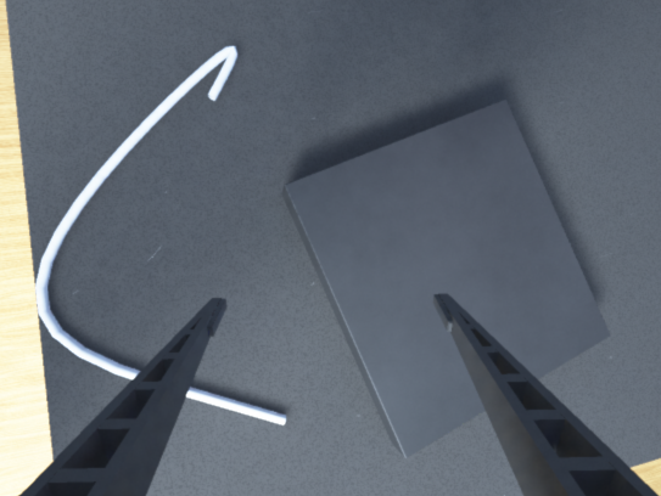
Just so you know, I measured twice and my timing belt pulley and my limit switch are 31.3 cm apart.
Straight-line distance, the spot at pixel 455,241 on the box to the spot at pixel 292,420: 18.4 cm.
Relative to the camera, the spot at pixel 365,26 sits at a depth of 33.6 cm.
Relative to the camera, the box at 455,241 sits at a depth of 30 cm.
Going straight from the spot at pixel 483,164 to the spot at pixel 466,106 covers 7 cm.
